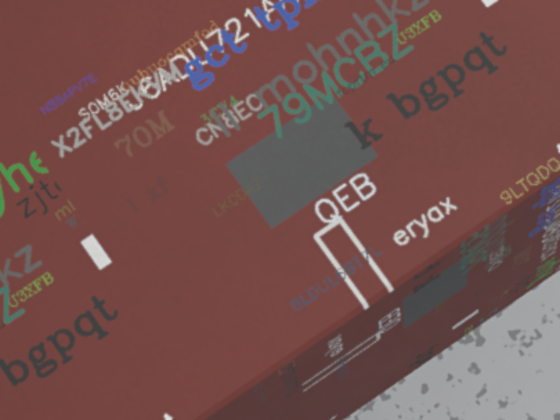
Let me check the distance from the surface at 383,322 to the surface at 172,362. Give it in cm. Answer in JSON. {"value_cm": 3.6}
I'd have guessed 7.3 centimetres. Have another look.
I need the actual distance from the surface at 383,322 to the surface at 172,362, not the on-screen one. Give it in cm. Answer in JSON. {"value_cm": 3.6}
